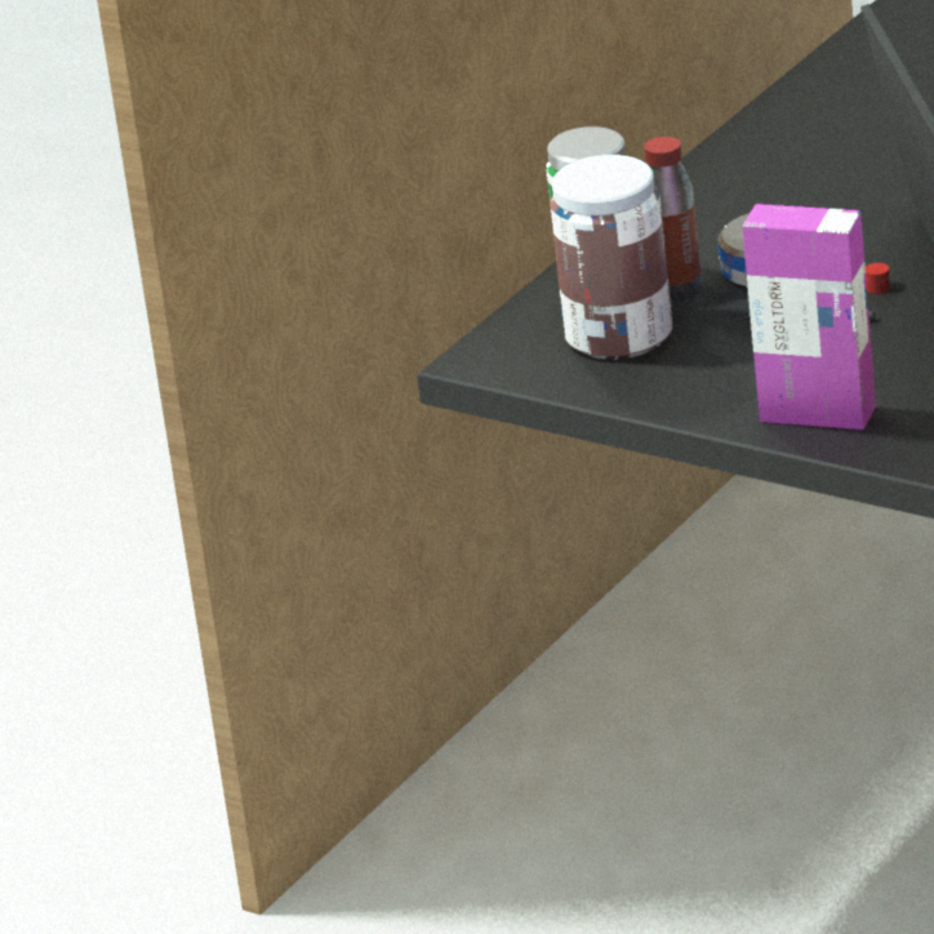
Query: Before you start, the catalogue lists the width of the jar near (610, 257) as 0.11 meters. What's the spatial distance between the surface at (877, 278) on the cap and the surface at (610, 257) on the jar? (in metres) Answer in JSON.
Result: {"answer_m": 0.31}
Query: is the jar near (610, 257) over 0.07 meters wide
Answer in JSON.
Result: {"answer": true}
